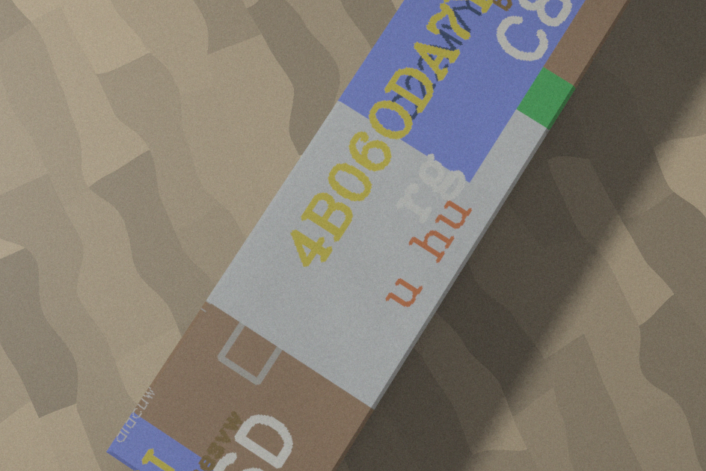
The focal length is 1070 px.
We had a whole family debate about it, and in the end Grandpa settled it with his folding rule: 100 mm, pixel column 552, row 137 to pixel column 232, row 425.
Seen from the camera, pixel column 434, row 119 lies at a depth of 197 mm.
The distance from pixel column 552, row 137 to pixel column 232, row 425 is 100 mm.
